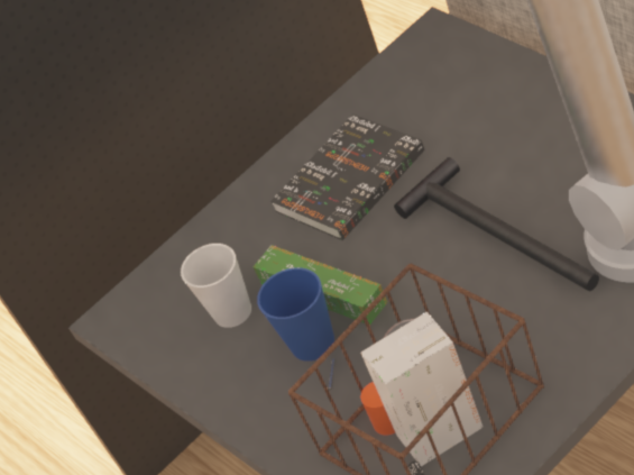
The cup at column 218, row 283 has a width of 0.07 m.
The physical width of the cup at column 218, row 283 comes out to 0.07 m.
